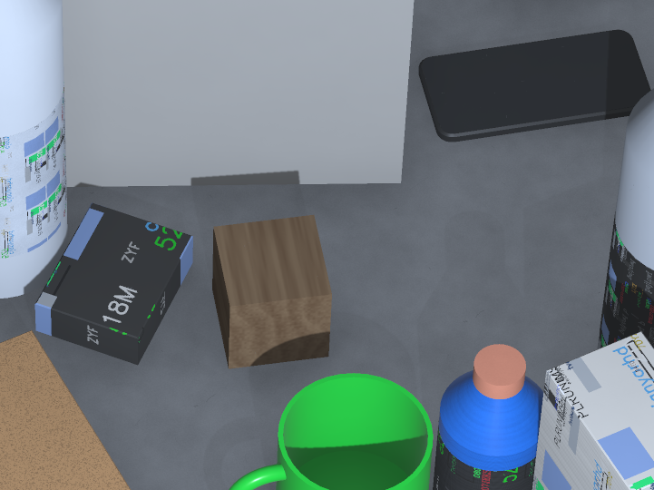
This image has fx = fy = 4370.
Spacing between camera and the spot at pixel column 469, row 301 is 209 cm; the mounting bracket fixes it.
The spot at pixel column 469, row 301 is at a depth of 209 cm.
